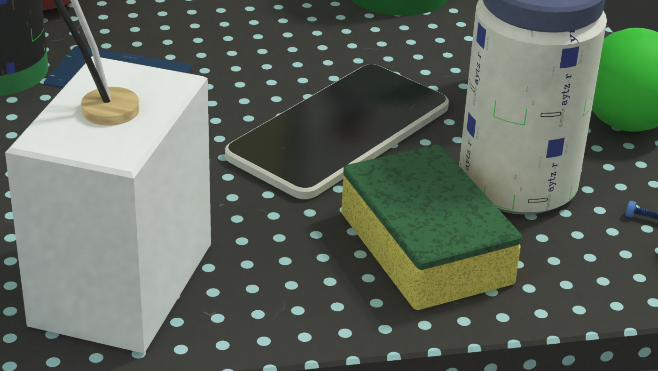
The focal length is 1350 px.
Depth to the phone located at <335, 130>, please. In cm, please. 83.9 centimeters
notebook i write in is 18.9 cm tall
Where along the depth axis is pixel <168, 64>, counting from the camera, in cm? 91.4 centimeters
